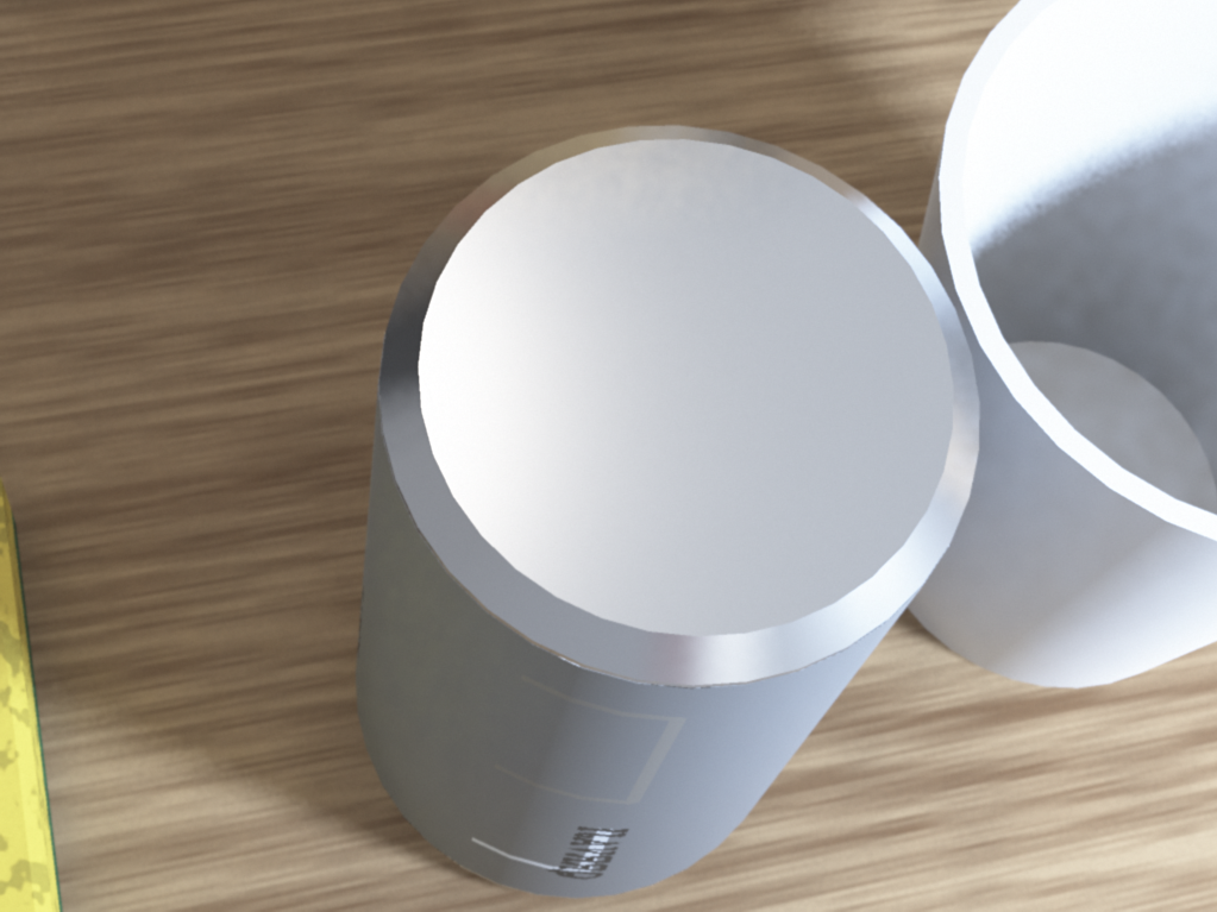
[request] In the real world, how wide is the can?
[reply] It's about 65mm across.
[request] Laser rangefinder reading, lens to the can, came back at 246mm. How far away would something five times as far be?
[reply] Going by the figure you gave, it's 1230mm.
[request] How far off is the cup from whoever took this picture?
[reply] 377mm.
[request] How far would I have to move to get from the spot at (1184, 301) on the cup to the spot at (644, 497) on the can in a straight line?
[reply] I get 157mm.
